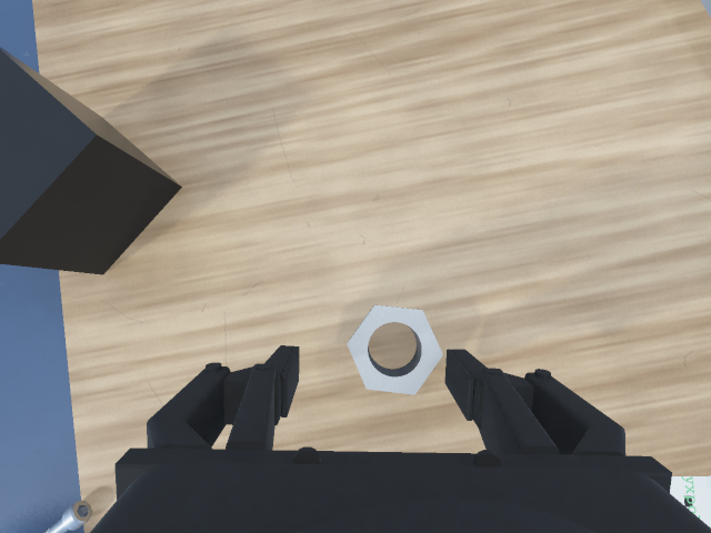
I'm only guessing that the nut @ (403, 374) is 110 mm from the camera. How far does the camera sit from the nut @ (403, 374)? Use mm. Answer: Its depth is about 142 mm.
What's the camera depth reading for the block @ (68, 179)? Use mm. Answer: It's 120 mm away.
